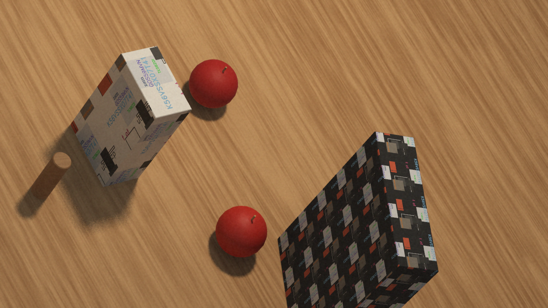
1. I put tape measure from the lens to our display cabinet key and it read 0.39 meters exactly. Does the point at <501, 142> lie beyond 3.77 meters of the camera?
No.
